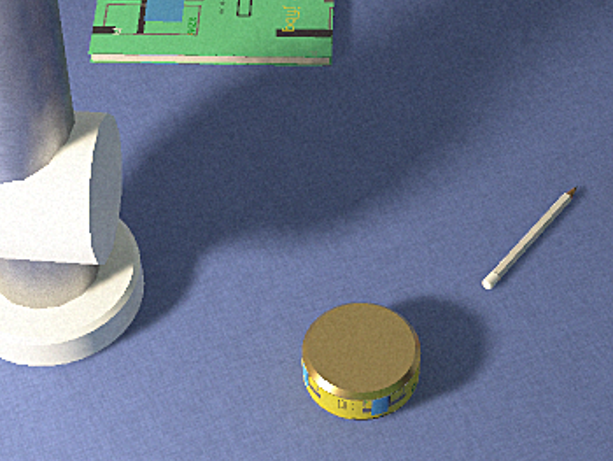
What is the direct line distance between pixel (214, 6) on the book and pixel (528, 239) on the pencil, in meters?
The distance is about 0.364m.
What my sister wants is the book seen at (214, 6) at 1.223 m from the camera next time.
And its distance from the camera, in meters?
That's 1.296m.
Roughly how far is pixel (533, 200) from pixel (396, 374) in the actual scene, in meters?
Somewhere around 0.223m.
